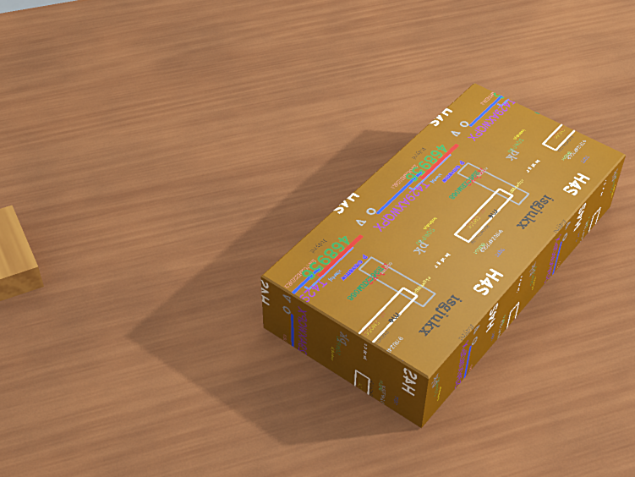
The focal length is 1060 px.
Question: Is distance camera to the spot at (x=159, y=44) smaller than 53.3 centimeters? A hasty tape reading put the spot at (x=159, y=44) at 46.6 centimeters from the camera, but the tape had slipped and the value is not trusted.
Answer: No.

